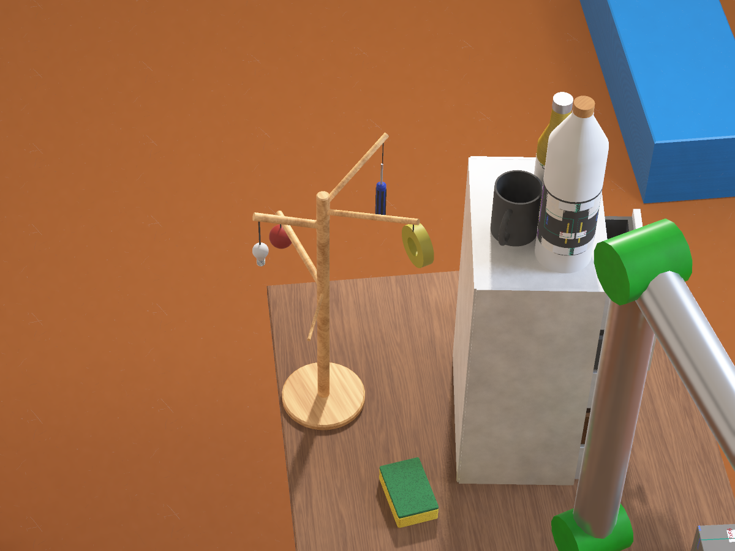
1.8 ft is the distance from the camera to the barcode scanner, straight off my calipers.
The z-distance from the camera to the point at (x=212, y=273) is 14.6 ft.
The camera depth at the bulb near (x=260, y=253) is 9.5 ft.
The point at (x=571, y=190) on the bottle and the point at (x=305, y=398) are 2.6 ft apart.
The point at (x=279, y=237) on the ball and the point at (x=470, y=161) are 1.3 ft apart.
